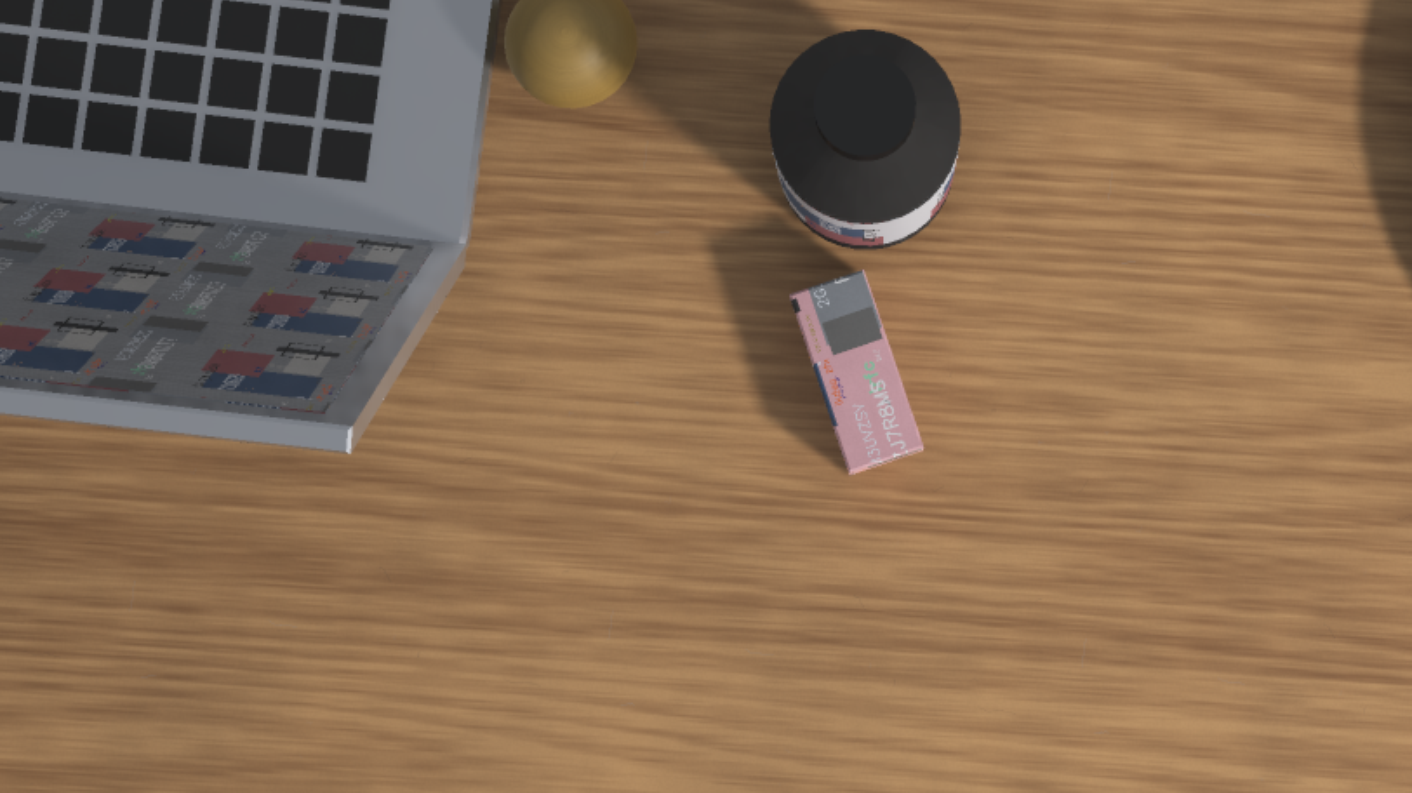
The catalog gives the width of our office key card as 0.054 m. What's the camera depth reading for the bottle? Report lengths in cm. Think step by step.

Physical span ≈ 5.7 cm
Edge pixels: (771, 139), (959, 139)
Span in pixels = 959 - 771 = 188 px
Focal length ≈ 3600 px
Depth = focal length * physical span / span in pixels = 3600 * 5.7 / 188 = 109.1 cm
